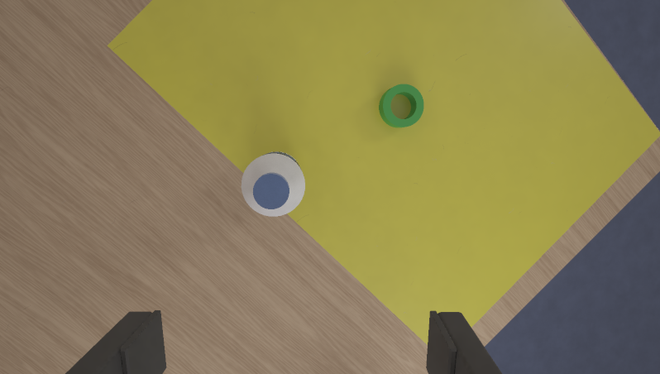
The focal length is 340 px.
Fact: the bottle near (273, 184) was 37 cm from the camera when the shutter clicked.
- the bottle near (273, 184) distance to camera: 37 cm
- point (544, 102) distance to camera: 58.6 cm
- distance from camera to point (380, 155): 56.3 cm
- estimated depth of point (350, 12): 52.9 cm
